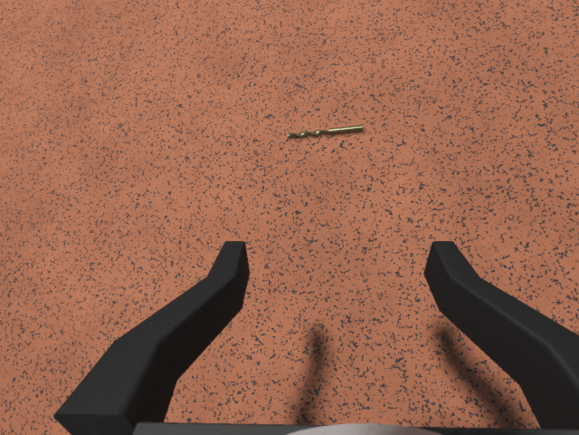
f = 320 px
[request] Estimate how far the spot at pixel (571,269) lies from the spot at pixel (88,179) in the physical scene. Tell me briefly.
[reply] approx 366 millimeters
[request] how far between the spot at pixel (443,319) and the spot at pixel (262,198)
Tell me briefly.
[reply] Roughly 149 millimeters.
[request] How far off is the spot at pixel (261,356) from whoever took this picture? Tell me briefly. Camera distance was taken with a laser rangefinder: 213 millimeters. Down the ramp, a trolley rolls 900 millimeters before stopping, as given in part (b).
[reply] That's 213 millimeters.
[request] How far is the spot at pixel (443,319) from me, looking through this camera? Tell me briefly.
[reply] It's 194 millimeters away.
